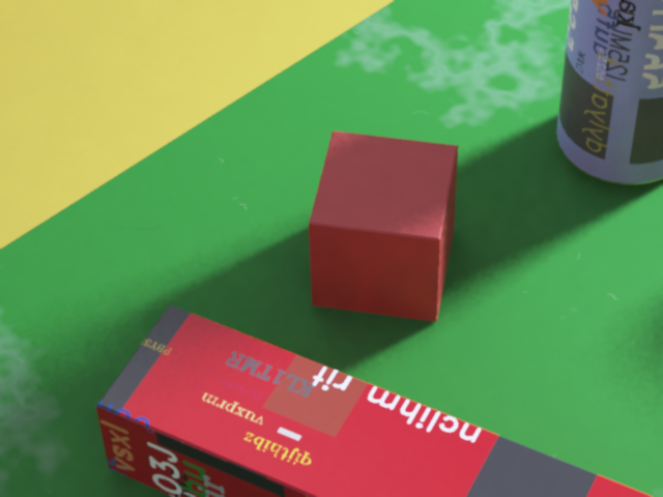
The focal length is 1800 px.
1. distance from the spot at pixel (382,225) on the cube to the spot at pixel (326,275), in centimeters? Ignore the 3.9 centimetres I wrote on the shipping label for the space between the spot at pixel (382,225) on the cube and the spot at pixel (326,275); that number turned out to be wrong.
3.4 centimetres
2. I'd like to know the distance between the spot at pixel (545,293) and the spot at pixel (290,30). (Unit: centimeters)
123.2 centimetres
